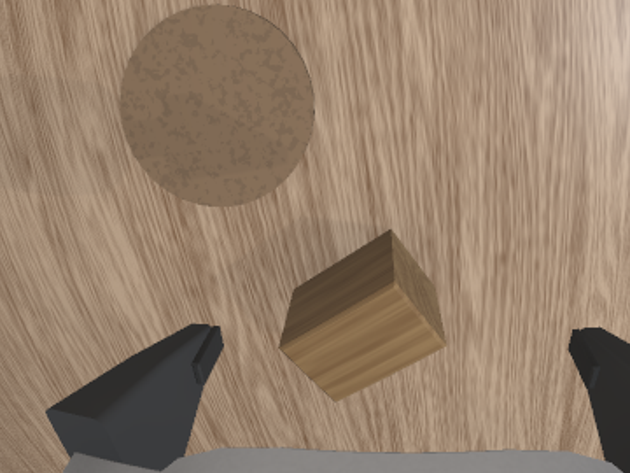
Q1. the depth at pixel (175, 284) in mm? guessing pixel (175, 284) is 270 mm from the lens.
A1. 245 mm

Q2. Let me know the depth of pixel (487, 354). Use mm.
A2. 245 mm

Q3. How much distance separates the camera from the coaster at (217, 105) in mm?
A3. 197 mm

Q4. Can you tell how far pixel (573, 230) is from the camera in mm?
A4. 206 mm

